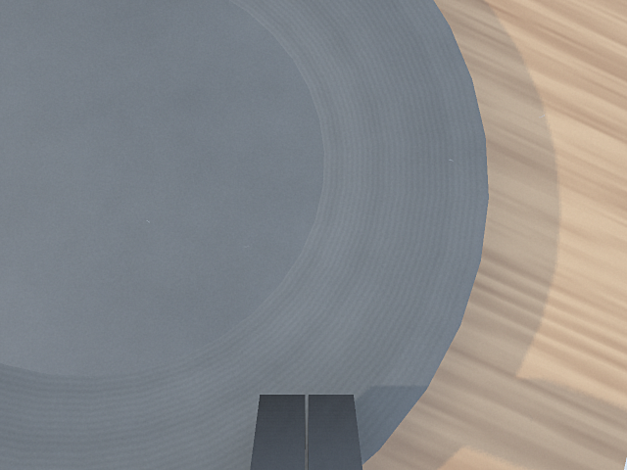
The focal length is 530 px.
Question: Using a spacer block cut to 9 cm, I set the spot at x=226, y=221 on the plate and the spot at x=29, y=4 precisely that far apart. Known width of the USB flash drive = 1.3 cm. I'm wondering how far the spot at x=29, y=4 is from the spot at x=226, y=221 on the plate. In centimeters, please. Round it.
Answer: 9 cm.

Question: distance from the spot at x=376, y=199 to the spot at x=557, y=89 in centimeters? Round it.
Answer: 8 cm.

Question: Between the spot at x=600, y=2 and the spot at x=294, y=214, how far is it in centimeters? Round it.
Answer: 14 cm.

